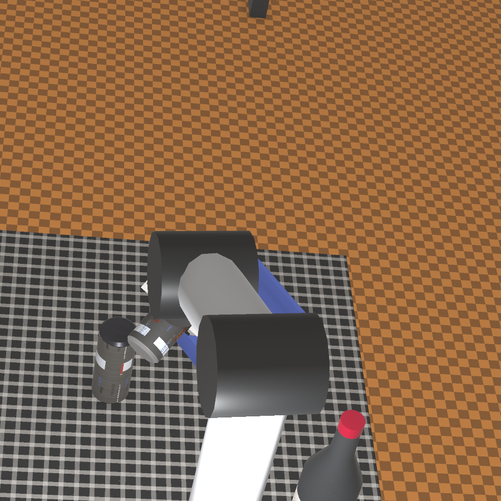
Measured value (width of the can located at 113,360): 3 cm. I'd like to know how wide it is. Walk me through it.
Actual span = 3.0 cm (your figure)
No estimate is needed, so the answer is 3.0 cm.
